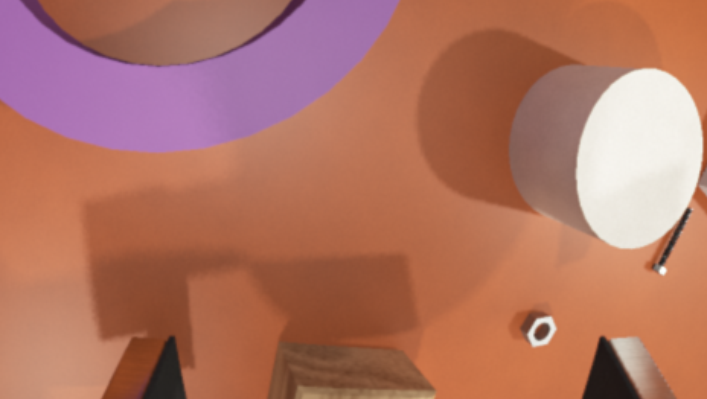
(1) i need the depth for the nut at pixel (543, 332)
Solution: 185 millimetres
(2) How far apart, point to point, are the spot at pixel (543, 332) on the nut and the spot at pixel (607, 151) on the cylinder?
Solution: 71 millimetres
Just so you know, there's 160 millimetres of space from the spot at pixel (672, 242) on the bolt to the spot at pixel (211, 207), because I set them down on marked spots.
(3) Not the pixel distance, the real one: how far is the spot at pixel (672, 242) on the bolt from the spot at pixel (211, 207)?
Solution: 160 millimetres
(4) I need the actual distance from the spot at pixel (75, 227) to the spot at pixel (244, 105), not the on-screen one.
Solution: 57 millimetres
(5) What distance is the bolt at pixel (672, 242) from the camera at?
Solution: 196 millimetres
